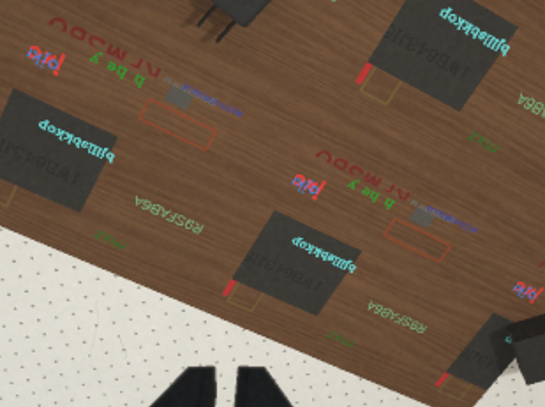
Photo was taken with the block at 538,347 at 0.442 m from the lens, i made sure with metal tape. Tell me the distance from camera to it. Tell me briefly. The camera is 0.442 m from the block at 538,347.
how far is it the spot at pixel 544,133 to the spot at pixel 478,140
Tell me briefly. I get 0.038 m.
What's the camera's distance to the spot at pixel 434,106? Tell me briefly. 0.377 m.
